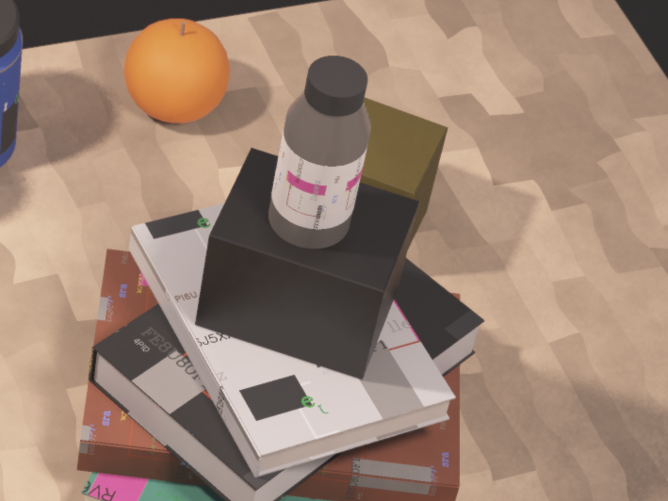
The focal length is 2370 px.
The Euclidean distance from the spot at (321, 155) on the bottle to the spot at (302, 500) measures 22.2 cm.
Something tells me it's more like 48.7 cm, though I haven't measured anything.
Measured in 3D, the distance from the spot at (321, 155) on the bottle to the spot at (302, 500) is 22.2 cm.
